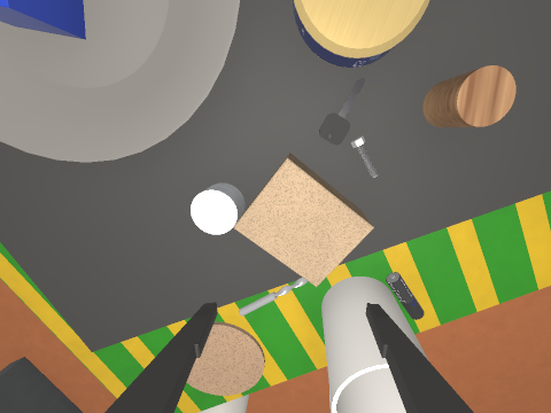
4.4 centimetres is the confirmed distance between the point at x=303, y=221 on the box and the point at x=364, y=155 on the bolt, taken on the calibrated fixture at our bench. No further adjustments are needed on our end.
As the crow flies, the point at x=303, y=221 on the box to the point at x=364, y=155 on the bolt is 4.4 centimetres.
